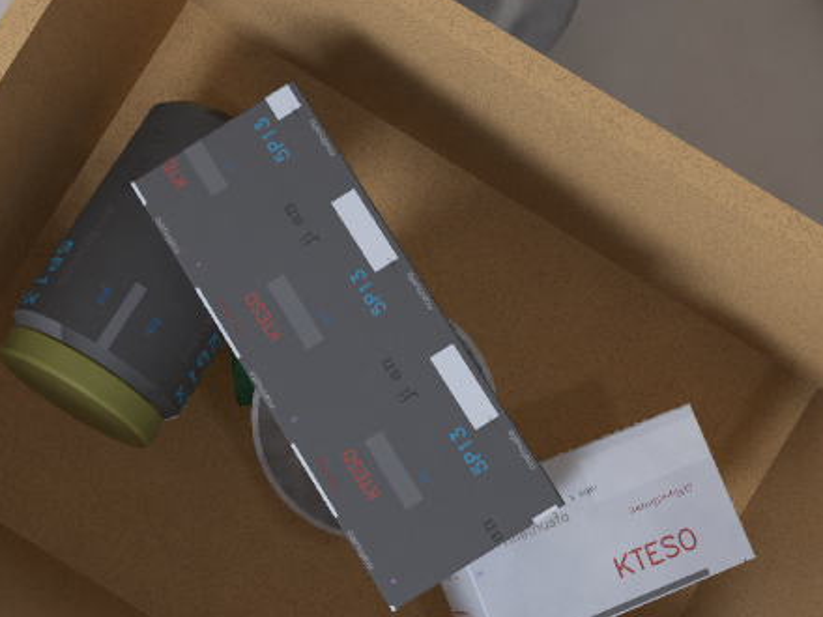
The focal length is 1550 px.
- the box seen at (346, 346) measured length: 19 centimeters
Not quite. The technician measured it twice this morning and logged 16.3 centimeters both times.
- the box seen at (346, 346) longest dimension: 16.3 centimeters
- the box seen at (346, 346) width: 6.3 centimeters
